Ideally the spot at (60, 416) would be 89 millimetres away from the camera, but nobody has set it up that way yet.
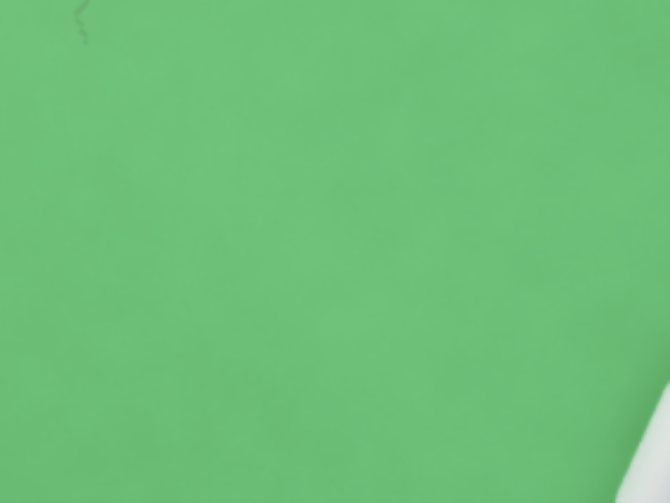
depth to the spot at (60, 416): 119 millimetres.
